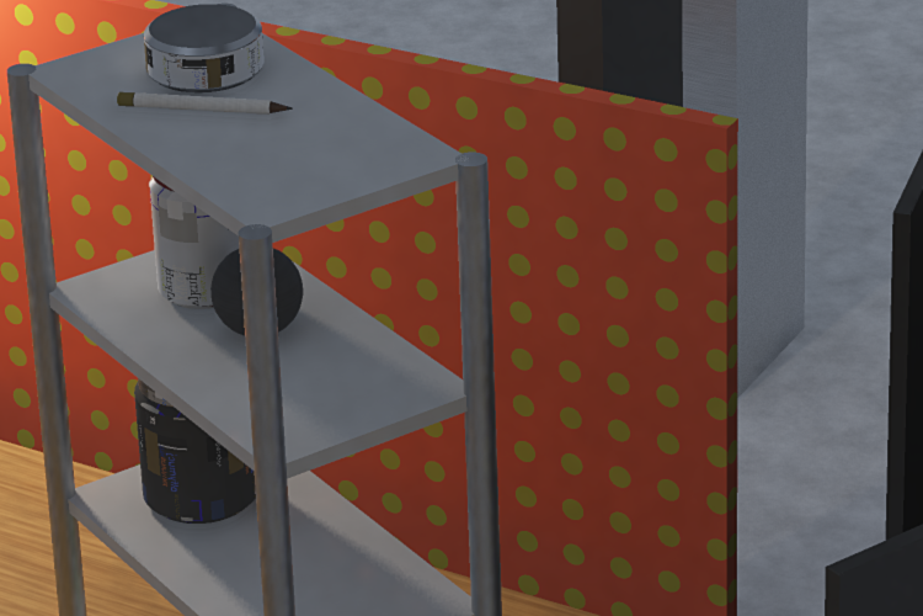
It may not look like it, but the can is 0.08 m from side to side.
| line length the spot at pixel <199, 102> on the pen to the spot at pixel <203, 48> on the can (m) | 0.04 |
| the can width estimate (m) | 0.08 |
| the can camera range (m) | 2.28 |
